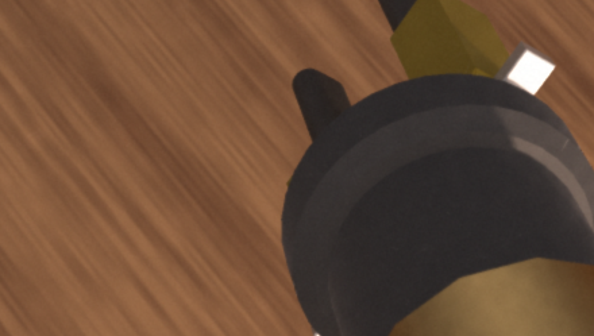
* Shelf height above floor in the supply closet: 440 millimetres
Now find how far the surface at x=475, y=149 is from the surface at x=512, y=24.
438 millimetres

